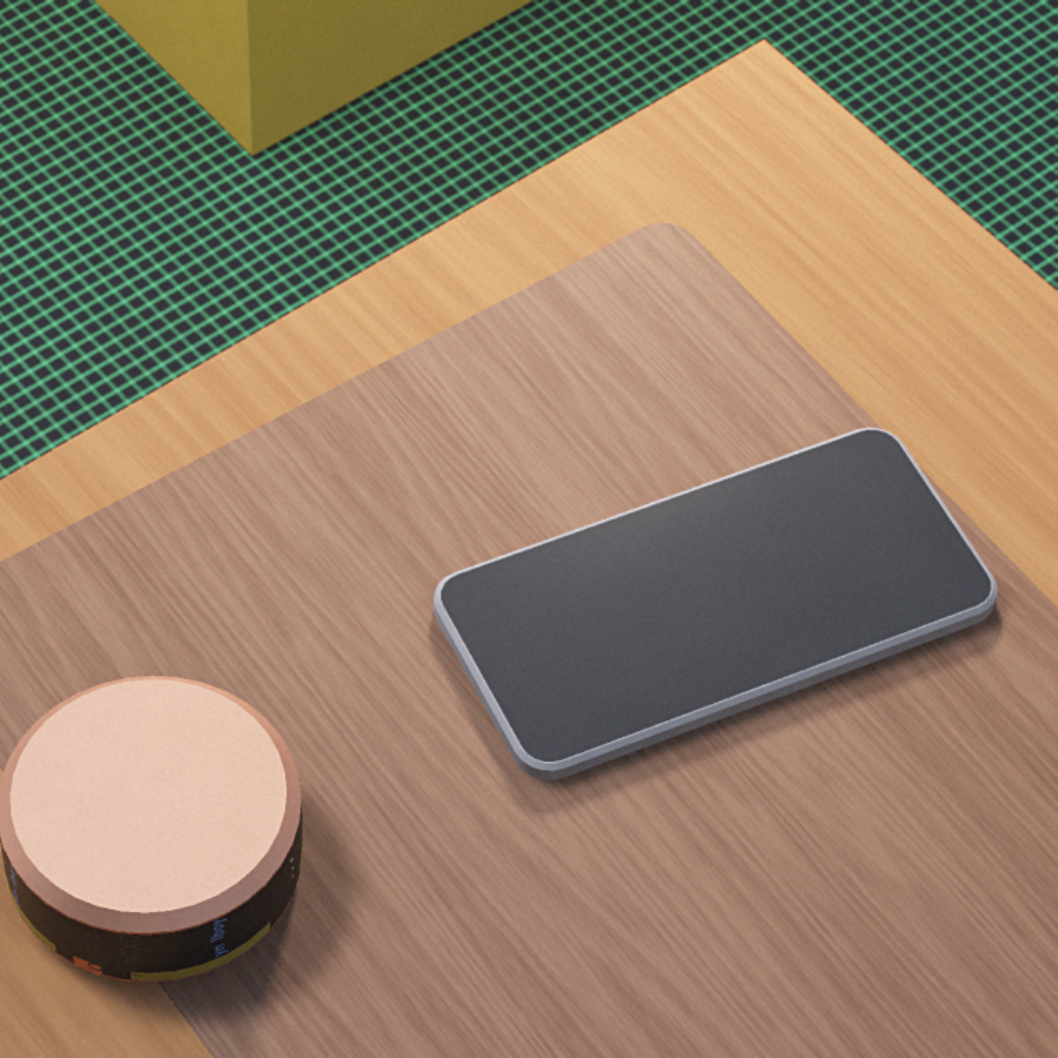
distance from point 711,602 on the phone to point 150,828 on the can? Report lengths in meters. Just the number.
0.191
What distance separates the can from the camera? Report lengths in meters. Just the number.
0.98
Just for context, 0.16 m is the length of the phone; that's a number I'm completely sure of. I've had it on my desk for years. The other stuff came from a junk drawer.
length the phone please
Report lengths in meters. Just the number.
0.16
